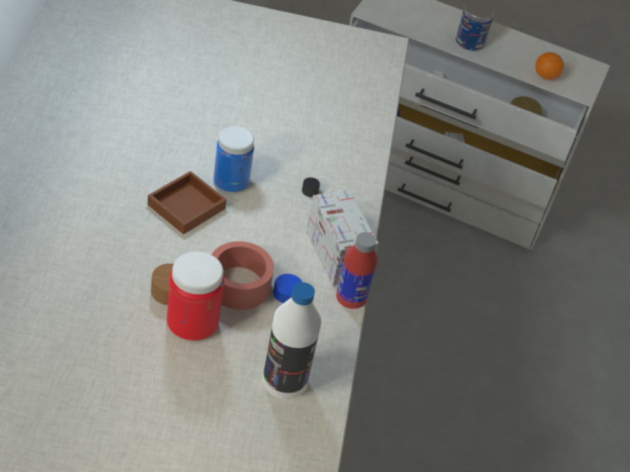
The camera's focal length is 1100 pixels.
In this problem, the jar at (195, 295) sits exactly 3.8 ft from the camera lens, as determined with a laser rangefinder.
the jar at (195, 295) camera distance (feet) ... 3.8
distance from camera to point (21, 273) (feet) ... 4.1
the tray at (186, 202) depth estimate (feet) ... 4.5
